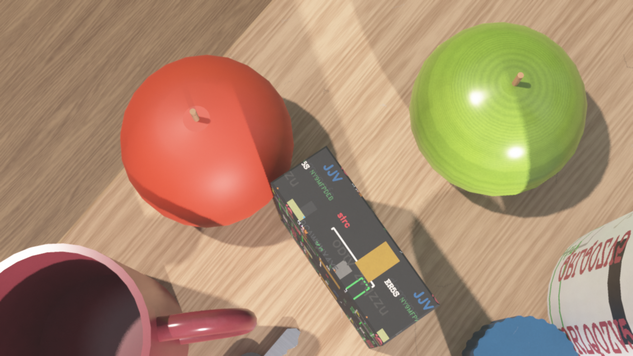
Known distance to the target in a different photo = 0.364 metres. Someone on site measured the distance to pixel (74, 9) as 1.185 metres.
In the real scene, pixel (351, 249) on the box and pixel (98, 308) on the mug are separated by 0.159 metres, point to point.
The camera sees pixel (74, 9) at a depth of 1.185 metres.
